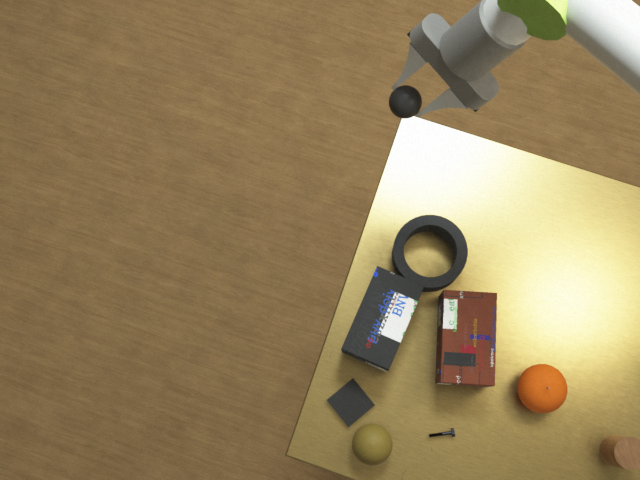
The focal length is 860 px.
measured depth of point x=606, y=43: 774 millimeters.
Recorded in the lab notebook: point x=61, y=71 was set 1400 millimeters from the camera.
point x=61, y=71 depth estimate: 1400 millimeters.
